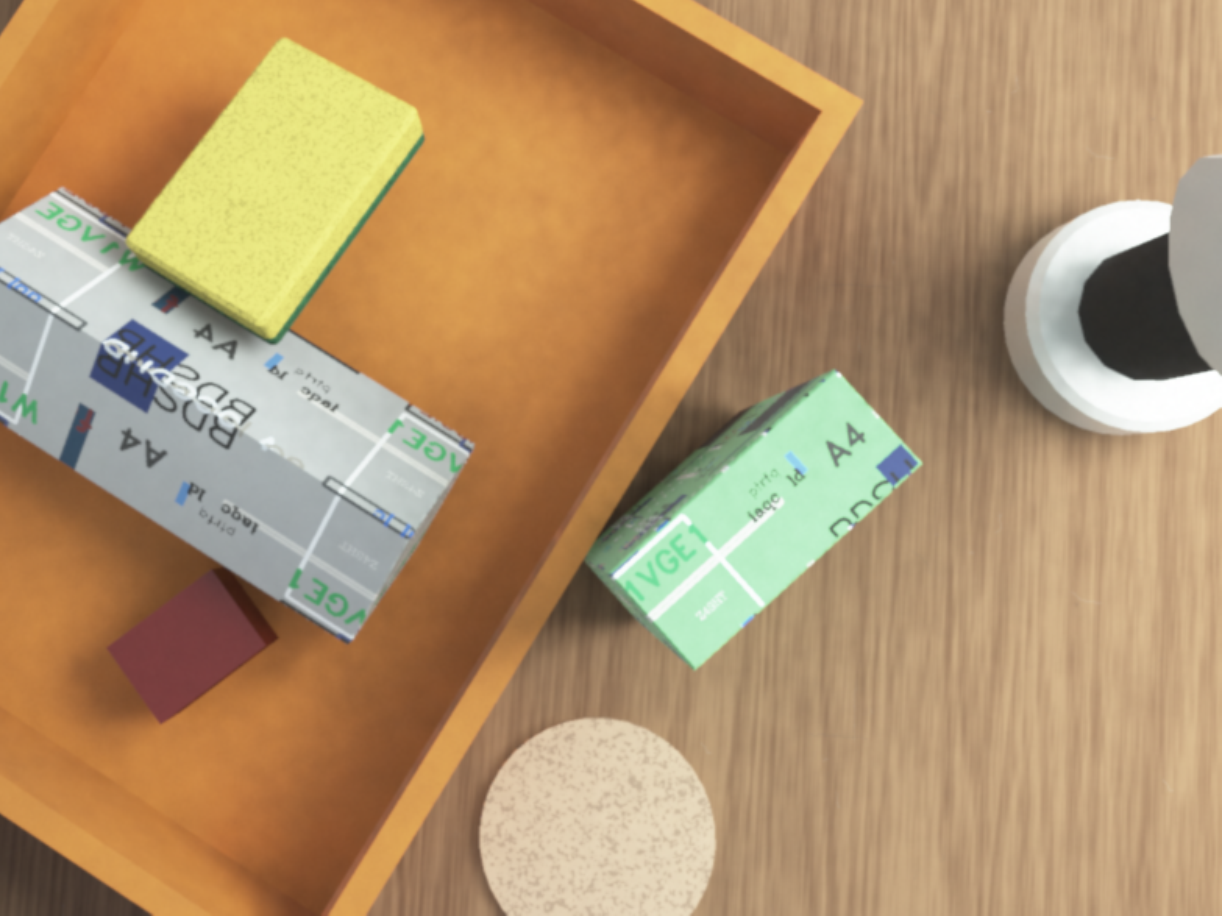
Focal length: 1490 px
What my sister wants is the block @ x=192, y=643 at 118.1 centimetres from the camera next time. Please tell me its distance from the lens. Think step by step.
Real span: about 3.7 cm
Edge pixels: (164, 606), (220, 681)
Apparent span = sqrt((220 - 164)^2 + (681 - 606)^2) = 94 px
Depth = focal length * real span / apparent span = 1490 * 3.7 / 94 = 58.6 cm
